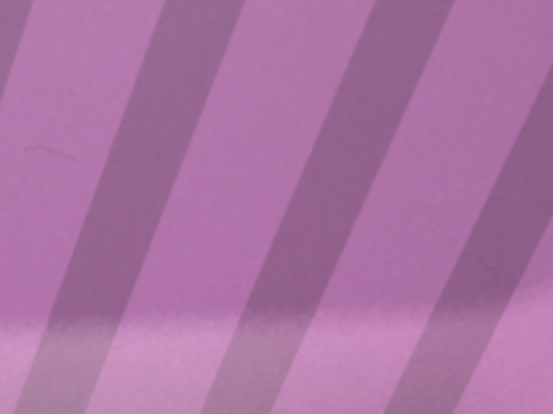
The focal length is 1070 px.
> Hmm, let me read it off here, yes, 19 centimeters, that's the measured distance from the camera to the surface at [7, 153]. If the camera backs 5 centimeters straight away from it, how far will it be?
That would be 24 centimeters.
